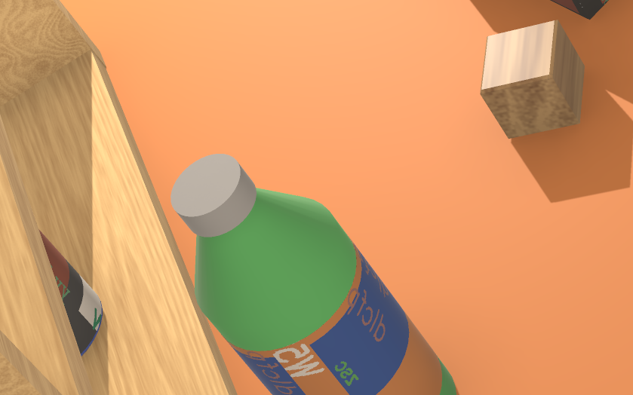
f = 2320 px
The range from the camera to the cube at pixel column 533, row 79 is 1018mm.
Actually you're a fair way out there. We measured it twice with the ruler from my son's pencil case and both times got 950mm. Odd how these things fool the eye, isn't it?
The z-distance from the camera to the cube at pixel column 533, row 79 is 950mm.
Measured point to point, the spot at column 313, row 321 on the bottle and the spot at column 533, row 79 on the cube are 175mm apart.
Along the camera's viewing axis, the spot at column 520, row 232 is 945mm out.
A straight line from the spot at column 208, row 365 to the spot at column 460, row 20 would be 203mm long.
